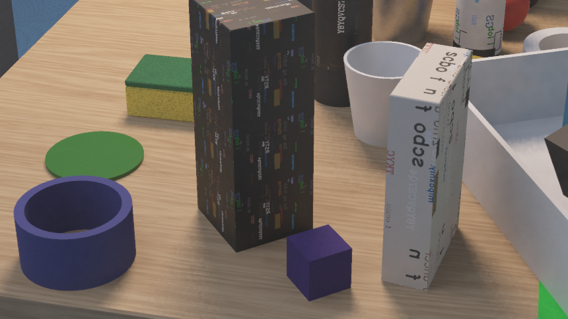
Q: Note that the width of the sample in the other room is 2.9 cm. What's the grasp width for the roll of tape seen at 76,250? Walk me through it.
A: Depth ≈ 89.4 cm
Opposite edges: (17, 241), (133, 225)
Size in the image = sqrt((133 - 17)^2 + (241 - 225)^2) = 117 px
Focal length ≈ 1150 px
Real size = depth * size in the image / focal length = 89.4 * 117 / 1150 = 9.1 cm
